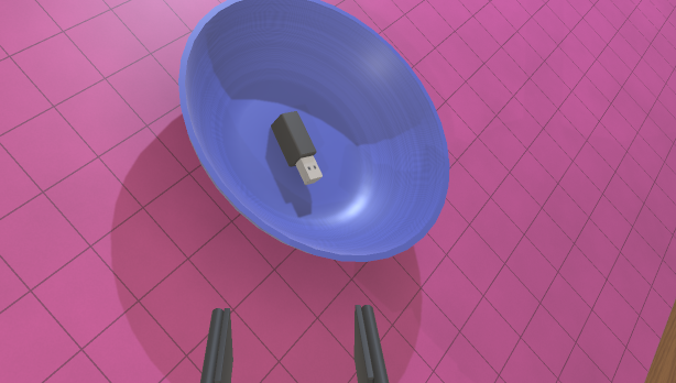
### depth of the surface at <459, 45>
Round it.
about 48 centimetres

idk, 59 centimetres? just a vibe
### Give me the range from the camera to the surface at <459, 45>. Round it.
about 48 centimetres

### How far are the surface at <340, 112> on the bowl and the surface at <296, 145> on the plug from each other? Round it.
about 5 centimetres

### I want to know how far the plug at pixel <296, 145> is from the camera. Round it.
about 34 centimetres

